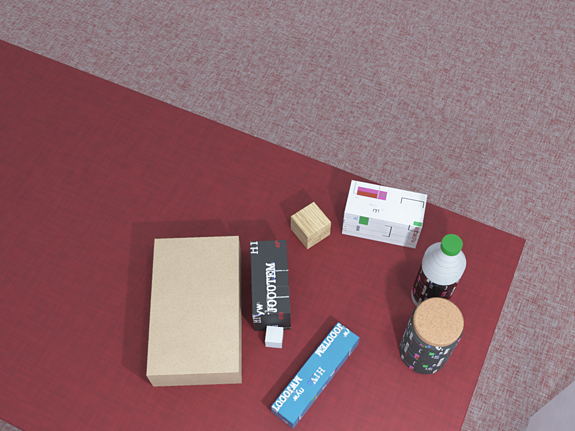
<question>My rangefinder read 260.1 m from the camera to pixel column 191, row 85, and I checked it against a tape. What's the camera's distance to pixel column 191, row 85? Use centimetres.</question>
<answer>About 260.1 centimeters, going by the photo. Is 260.1 m a typo?</answer>
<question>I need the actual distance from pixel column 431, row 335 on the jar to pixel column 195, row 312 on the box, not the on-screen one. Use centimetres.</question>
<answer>About 37.1 centimeters</answer>
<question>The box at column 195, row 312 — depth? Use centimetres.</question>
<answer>About 115.9 centimeters</answer>
